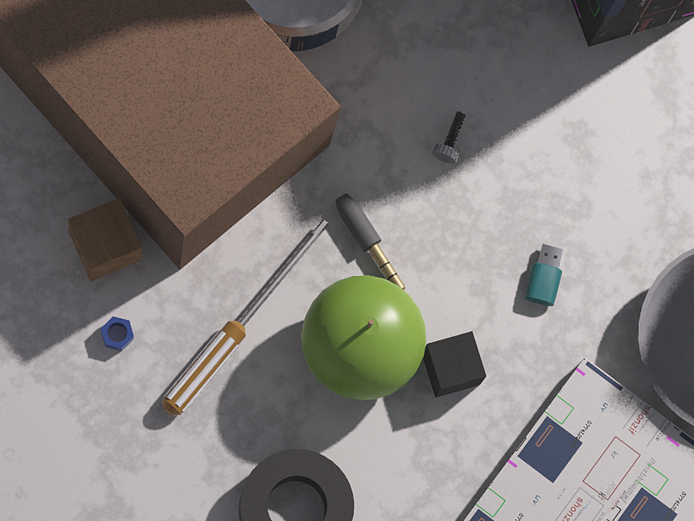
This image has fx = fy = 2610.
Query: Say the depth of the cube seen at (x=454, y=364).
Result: roughly 4.6 feet
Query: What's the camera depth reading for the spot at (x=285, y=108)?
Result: roughly 4.5 feet
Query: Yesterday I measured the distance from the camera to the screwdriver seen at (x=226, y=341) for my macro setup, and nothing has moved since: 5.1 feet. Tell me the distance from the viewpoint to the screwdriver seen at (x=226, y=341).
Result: 5.1 feet
